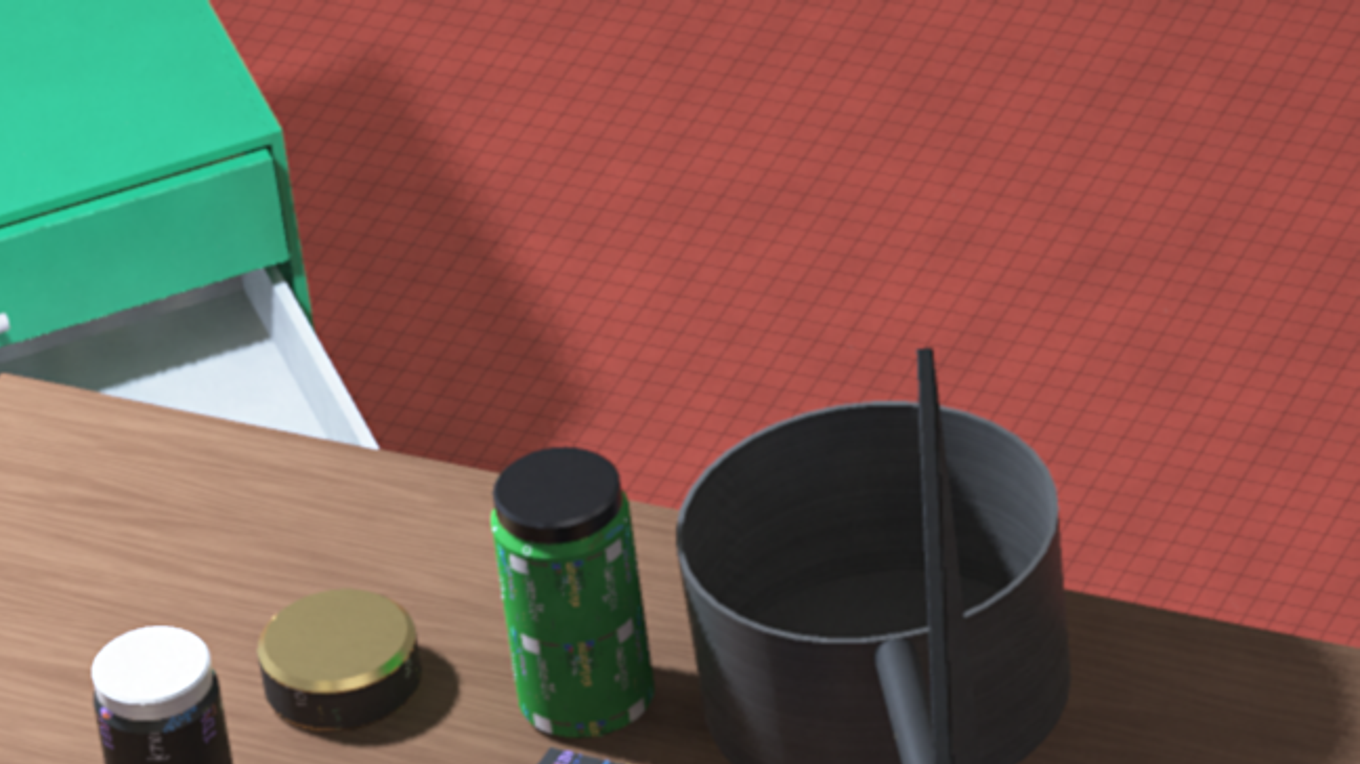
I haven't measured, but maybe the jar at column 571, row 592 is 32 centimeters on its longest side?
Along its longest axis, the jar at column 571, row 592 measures 16 centimeters.
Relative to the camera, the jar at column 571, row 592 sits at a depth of 549 centimeters.
